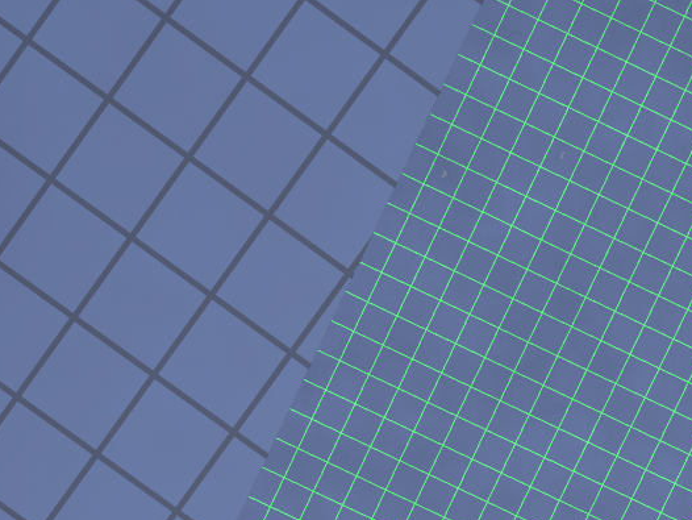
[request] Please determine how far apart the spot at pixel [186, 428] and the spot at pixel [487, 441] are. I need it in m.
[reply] around 0.135 metres
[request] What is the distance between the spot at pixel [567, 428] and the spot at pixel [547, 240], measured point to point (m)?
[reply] around 0.084 metres
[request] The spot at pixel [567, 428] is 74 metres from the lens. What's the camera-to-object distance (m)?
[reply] 74 metres can't be right. It looks like about 1.066 metres.
